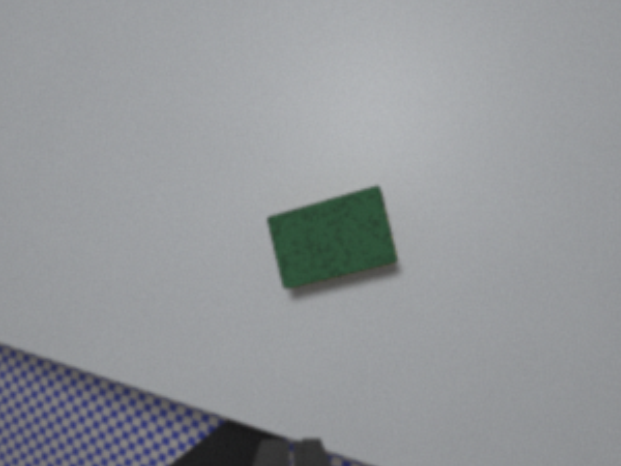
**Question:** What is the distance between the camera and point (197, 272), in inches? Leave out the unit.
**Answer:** 16.3

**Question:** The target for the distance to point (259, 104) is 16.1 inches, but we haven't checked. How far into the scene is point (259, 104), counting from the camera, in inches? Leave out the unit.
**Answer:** 16.3

